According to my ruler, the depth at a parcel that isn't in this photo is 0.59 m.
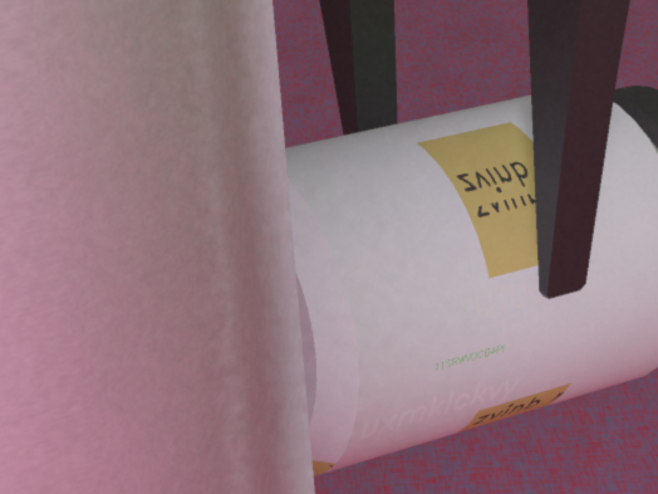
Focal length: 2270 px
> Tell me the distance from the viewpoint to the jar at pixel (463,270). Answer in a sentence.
The camera sees the jar at pixel (463,270) at a depth of 0.455 m.
